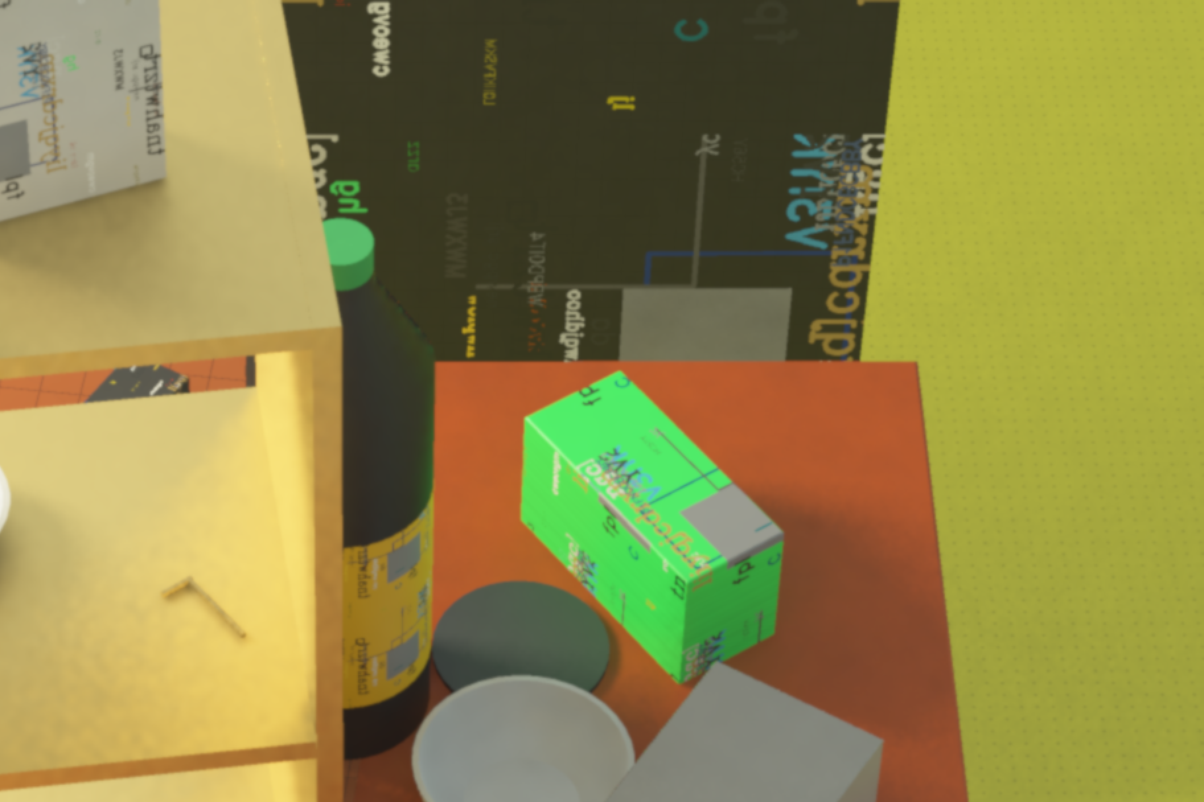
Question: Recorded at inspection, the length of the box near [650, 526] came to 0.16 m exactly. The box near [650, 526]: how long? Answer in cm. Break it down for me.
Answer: Physical span ≈ 16.0 cm, as given
Answer: 16.0 cm
